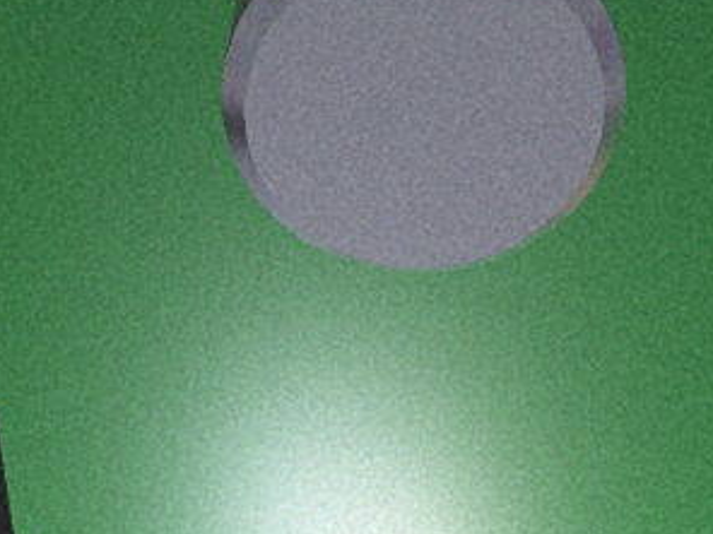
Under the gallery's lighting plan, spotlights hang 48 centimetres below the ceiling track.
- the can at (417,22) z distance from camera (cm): 19.4
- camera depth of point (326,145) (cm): 20.6
